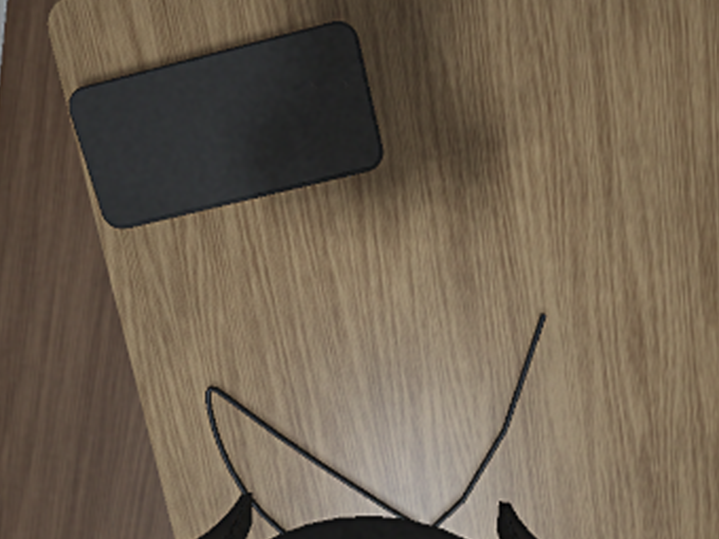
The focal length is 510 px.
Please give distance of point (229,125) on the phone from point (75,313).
approx 134 mm
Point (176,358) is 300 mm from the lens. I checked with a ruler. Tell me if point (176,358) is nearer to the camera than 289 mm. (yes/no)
no
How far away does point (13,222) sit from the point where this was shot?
Depth: 297 mm.
